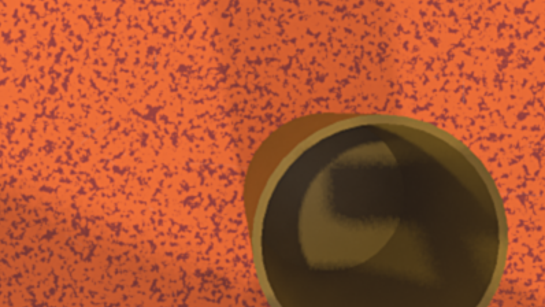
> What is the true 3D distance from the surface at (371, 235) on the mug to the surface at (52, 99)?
7.2 in.
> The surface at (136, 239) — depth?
9.4 in.
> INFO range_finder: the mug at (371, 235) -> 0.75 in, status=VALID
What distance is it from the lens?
About 9.7 in, going by the photo. Is 0.75 in a typo?
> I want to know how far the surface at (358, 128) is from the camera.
9.5 in.
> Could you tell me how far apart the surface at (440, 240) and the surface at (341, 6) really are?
4.9 in.
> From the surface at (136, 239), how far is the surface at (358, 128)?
5.2 in.
